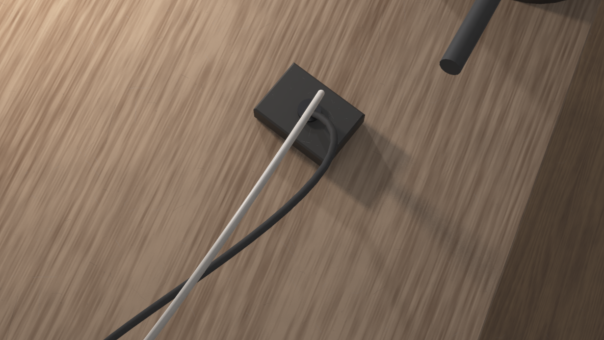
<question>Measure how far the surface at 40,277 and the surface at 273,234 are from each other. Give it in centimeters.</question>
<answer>24.3</answer>
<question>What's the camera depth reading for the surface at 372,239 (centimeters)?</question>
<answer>95.3</answer>
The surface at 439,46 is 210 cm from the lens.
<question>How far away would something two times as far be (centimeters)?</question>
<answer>420</answer>
